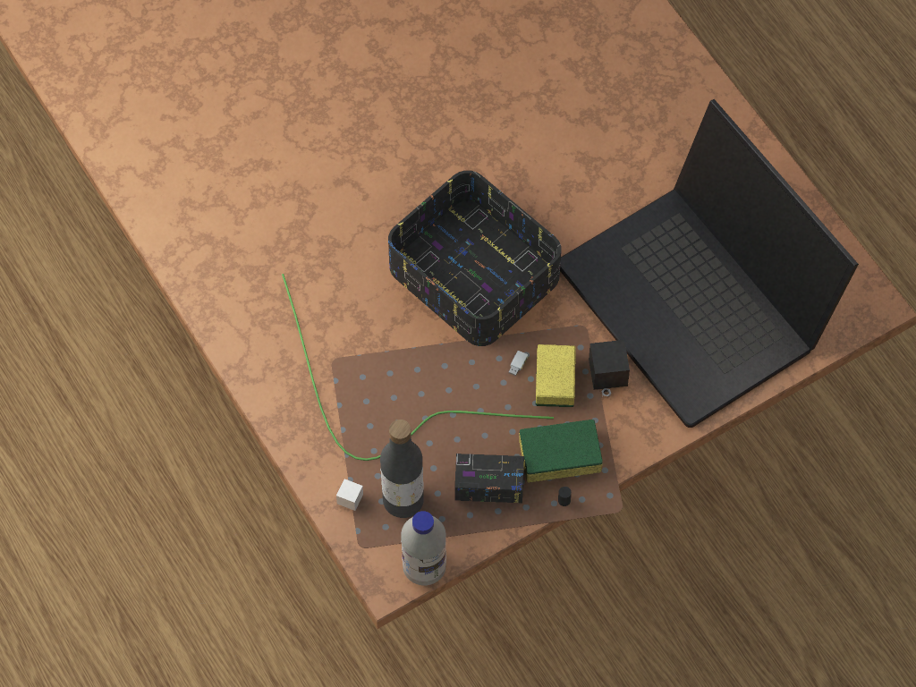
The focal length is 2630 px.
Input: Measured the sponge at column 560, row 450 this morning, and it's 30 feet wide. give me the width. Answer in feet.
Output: Roughly 0.3 feet. The 30 feet figure must have the wrong number or unit.
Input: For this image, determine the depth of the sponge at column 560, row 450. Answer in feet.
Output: about 12.6 feet
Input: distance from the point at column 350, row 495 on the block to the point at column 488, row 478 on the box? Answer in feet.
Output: about 0.7 feet
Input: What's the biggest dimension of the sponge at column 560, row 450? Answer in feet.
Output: about 0.4 feet
